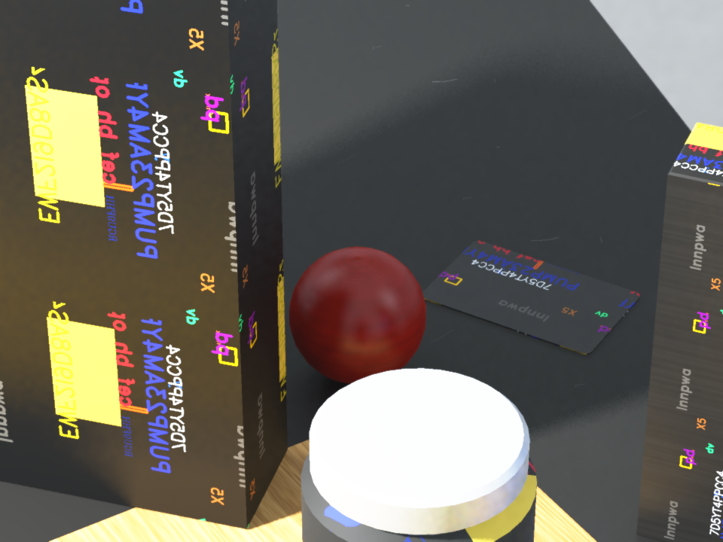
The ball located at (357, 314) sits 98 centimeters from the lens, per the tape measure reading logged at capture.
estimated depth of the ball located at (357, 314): 98 centimeters
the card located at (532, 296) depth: 107 centimeters
